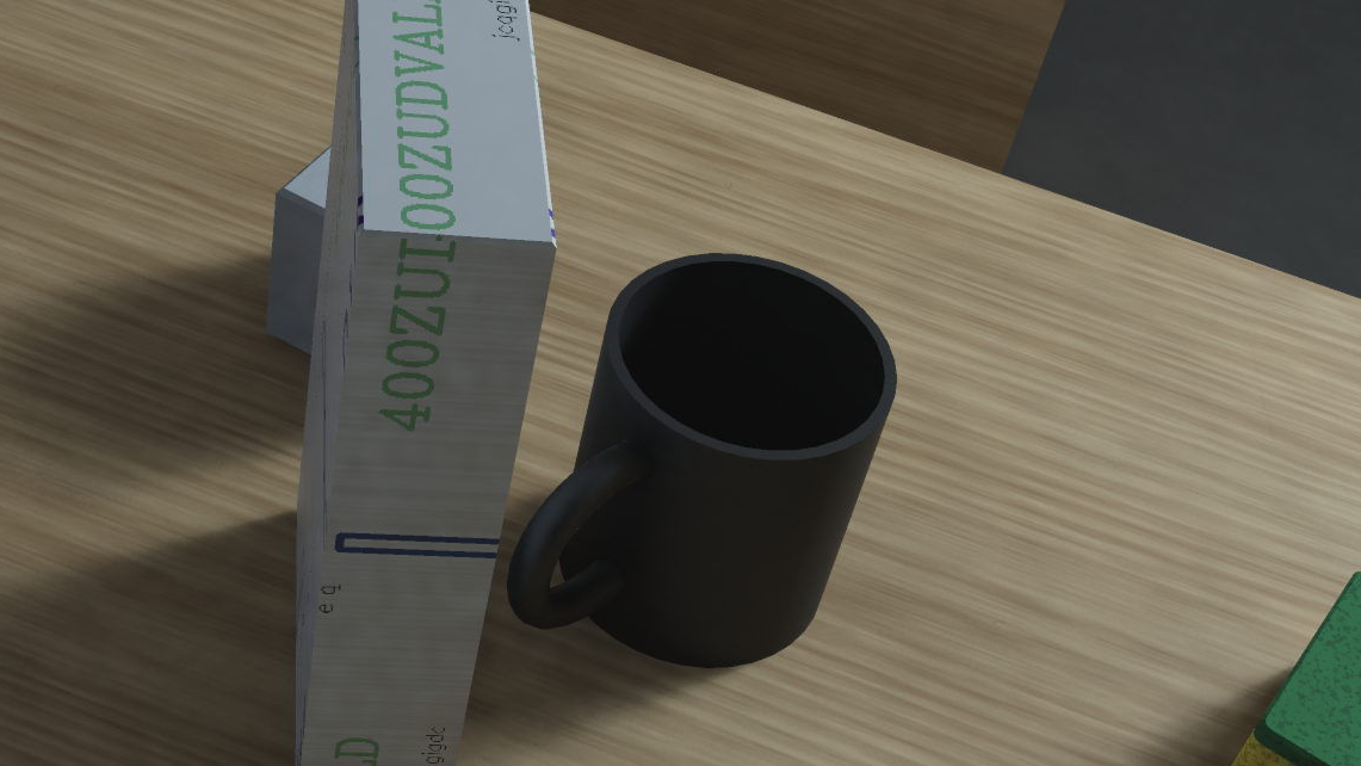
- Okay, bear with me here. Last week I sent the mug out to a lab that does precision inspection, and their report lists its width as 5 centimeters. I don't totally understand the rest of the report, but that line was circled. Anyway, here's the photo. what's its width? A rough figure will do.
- 5 centimeters
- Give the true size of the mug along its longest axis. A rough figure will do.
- 8 centimeters
